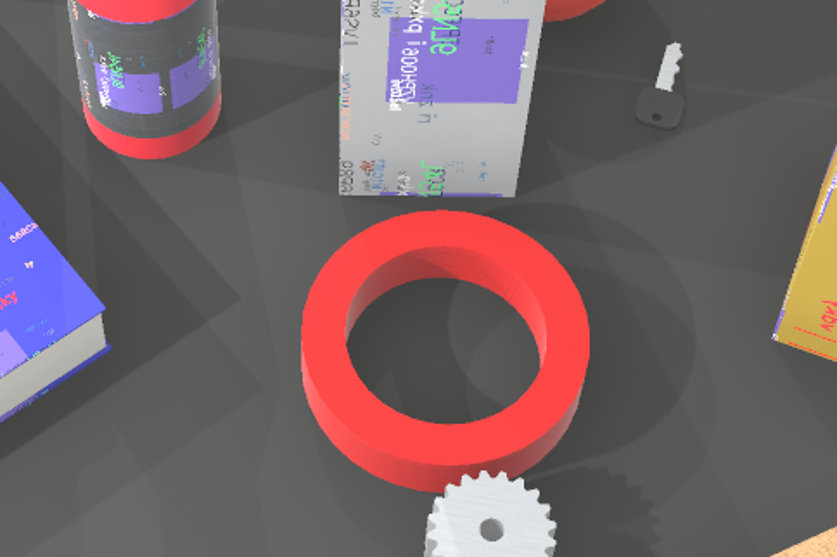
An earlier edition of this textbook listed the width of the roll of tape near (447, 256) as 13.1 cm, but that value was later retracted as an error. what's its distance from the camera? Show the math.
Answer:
Physical size ≈ 10.7 cm
Opposite edges: (301, 352), (588, 352)
Size in the image = 588 - 301 = 287 px
Focal length ≈ 2080 px
Distance = focal length · physical size / size in the image = 2080 · 10.7 / 287 = 77.5 cm
